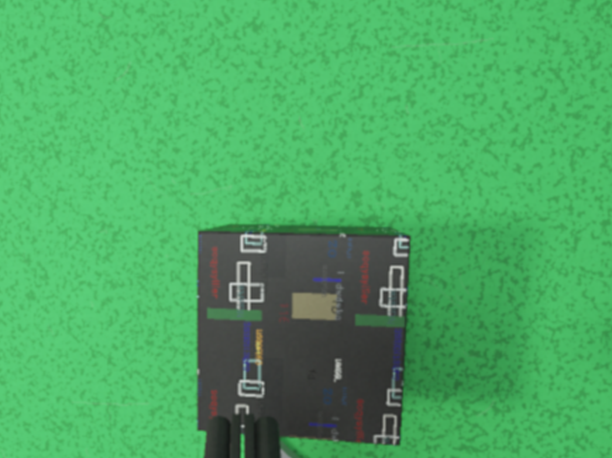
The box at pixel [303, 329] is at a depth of 7.4 inches.
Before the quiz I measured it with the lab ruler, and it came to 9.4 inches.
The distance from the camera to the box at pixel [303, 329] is 9.4 inches.
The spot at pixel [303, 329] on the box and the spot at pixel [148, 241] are 5.2 inches apart.
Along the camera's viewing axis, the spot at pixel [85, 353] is 12.9 inches out.
